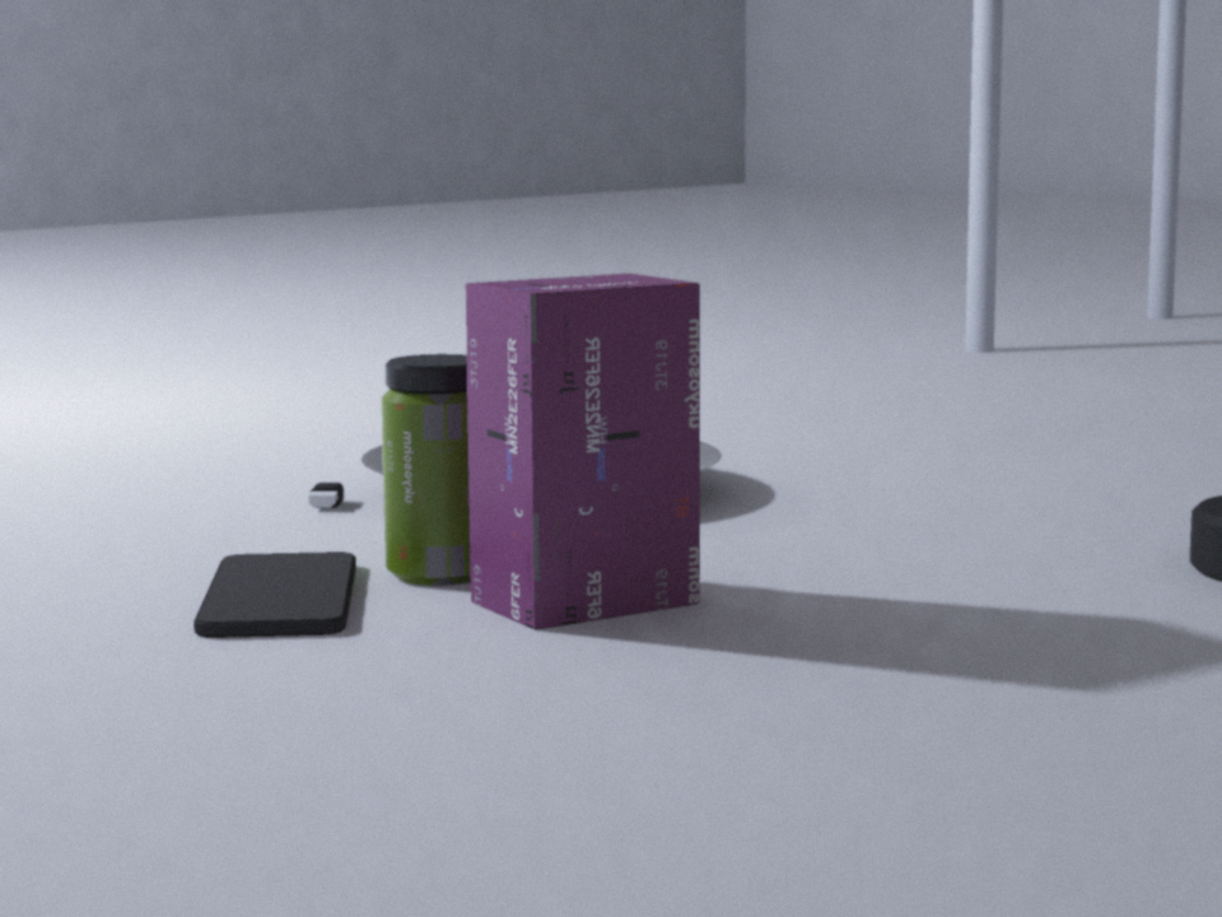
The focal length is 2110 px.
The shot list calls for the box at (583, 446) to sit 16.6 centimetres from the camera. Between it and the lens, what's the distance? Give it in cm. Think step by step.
Actual size ~ 11.7 cm
Opposite edges: (468, 453), (698, 449)
Apparent size = sqrt((698 - 468)**2 + (453 - 449)**2) = 230 px
Depth = focal length * actual size / apparent size = 2110 * 11.7 / 230 = 107.3 cm
